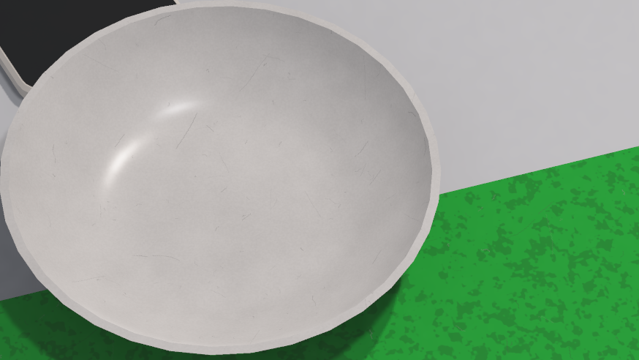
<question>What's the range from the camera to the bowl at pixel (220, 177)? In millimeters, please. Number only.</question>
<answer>639</answer>
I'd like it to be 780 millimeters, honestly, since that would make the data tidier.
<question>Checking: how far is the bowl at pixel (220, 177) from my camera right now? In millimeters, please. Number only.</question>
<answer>639</answer>
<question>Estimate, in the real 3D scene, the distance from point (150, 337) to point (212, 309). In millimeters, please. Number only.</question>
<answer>43</answer>
